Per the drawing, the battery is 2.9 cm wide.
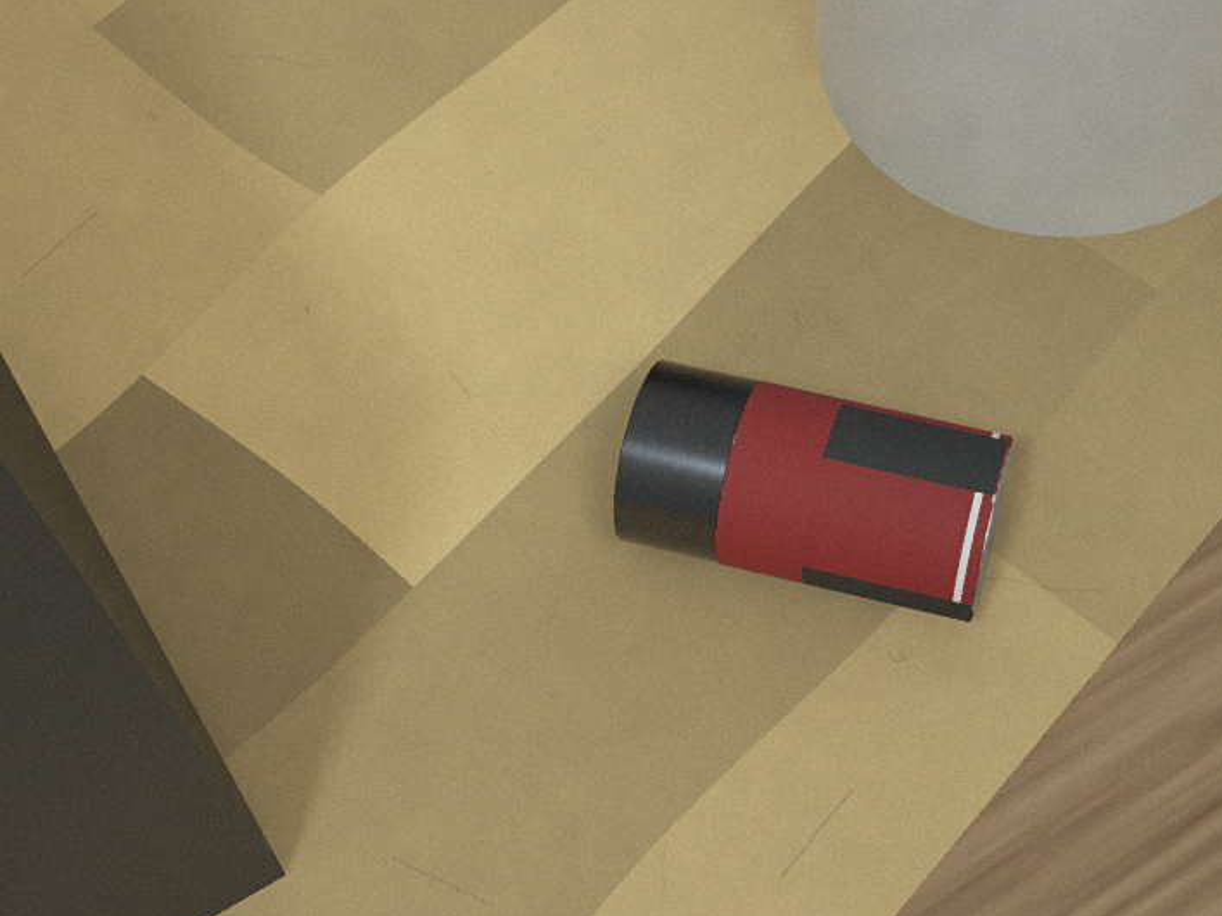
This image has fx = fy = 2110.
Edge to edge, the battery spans 2.9 cm.
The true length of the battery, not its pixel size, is 5.8 cm.
